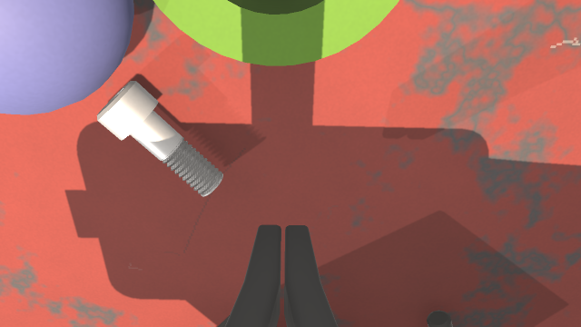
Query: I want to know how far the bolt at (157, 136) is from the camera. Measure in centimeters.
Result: Roughly 10.6 cm from the viewpoint.
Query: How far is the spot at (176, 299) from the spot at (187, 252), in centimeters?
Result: About 2.1 cm.
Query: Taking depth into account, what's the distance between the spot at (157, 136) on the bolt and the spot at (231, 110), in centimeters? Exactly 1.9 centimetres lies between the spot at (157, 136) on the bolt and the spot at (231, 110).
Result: 1.9 cm
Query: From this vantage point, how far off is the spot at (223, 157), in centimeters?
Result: 12.2 cm.
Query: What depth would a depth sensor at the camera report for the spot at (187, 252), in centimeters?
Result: The depth is 13.9 cm.
